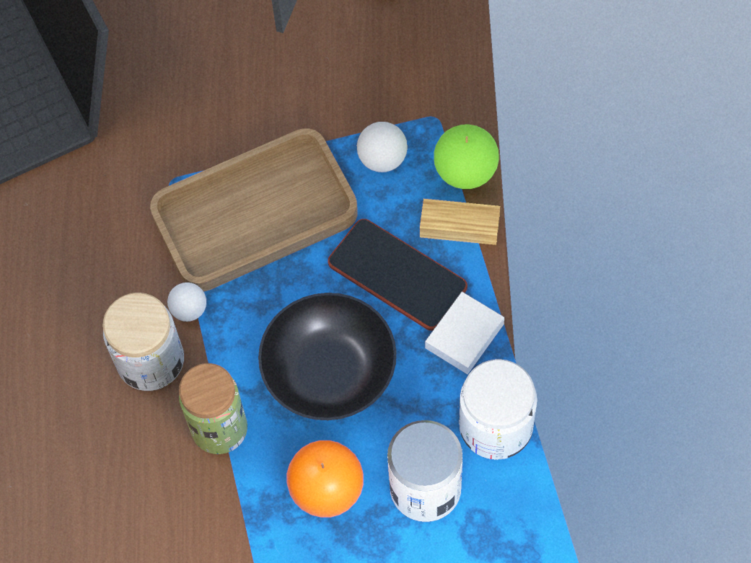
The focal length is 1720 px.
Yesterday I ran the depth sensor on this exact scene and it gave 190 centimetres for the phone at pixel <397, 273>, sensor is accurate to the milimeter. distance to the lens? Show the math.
Distance from the camera = 190.0 cm (from the question)
There's nothing to calculate: the depth is 190.0 cm.
